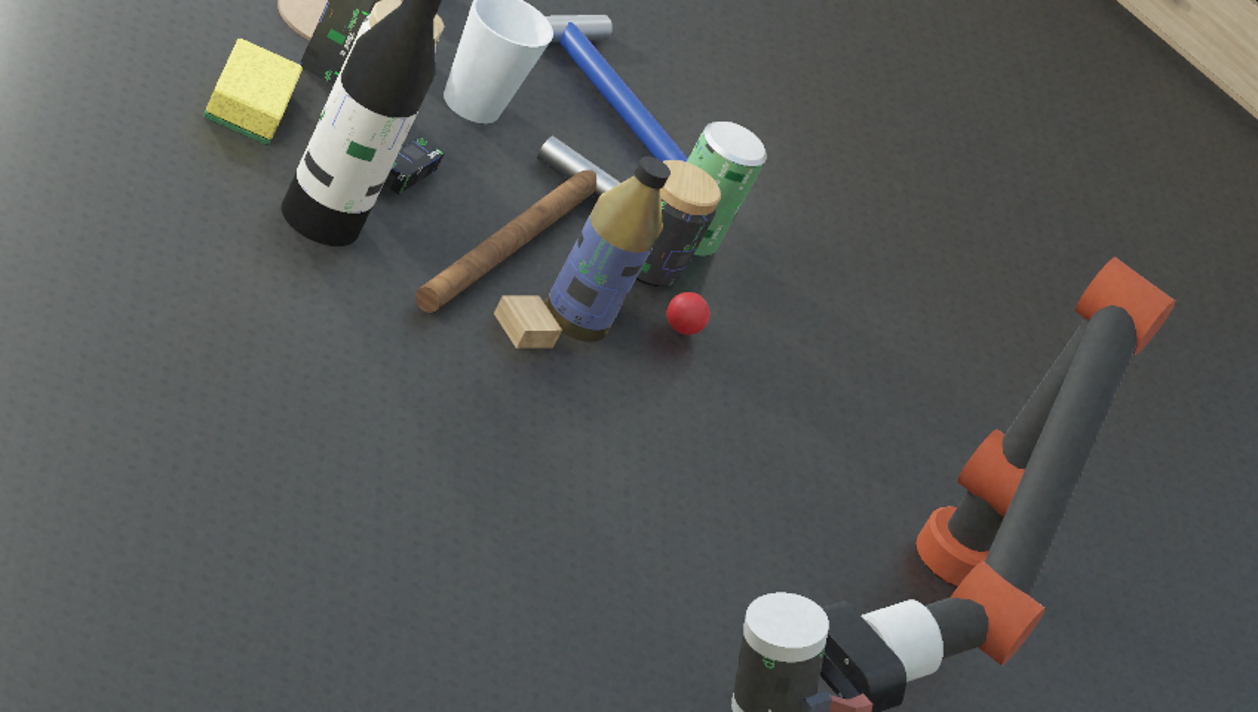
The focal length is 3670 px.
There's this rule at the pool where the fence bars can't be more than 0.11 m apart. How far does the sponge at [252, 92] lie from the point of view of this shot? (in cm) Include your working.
Actual span ≈ 6.4 cm
Endpoints: (221, 77), (285, 106)
Span in the image = √((285 − 221)² + (106 − 77)²) = 70 px
Depth = focal length × actual span / span in the image = 3670 × 6.4 / 70 = 335.5 cm
